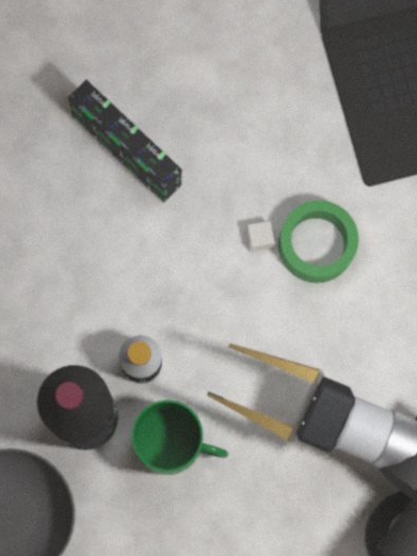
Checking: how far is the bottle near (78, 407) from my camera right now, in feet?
5.4 feet
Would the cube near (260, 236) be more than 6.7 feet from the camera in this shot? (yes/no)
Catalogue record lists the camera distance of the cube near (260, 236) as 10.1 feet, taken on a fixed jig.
yes
